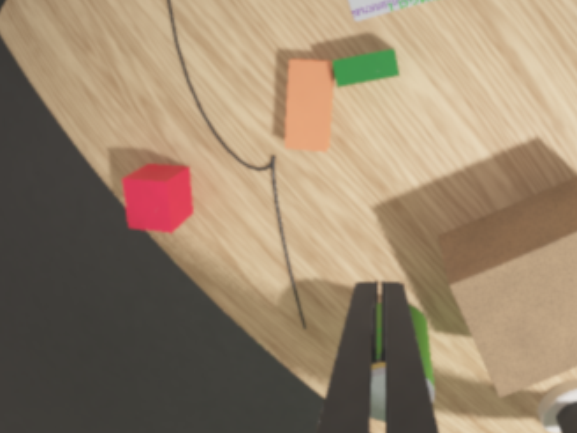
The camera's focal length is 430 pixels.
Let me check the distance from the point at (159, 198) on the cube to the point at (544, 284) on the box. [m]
Roughly 0.341 meters.
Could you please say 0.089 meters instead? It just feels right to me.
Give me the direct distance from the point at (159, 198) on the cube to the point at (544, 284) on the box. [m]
They're about 0.341 meters apart.
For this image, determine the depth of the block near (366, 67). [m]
I'd say 0.323 meters.
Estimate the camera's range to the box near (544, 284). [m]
Roughly 0.292 meters from the viewpoint.
